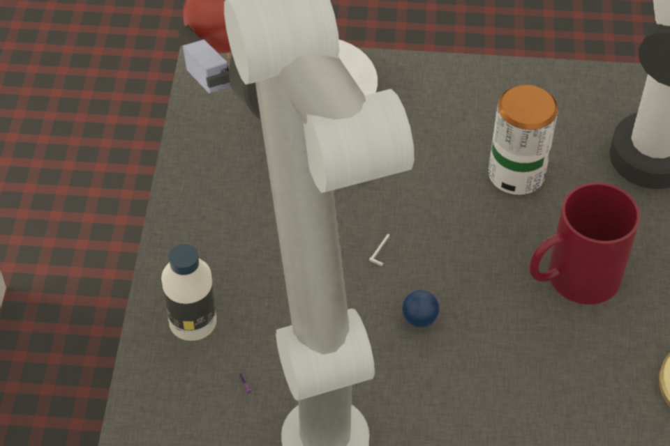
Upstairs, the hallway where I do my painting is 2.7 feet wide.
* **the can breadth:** 0.2 feet
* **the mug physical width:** 0.3 feet
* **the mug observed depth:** 4.6 feet
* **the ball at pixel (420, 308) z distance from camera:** 4.7 feet
